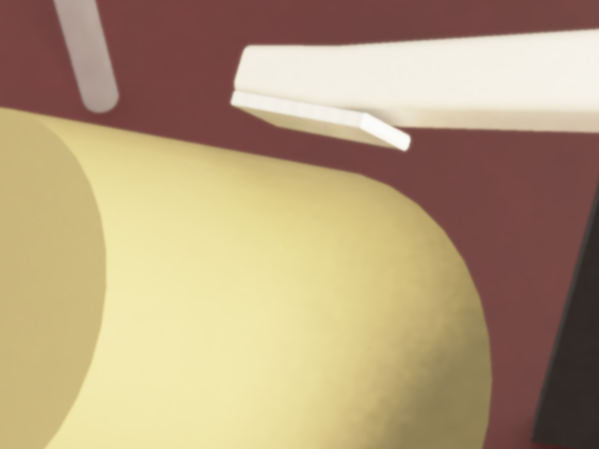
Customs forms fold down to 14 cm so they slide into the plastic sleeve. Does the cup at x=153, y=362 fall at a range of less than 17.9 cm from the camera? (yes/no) no
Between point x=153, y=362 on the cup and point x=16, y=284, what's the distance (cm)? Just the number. 2
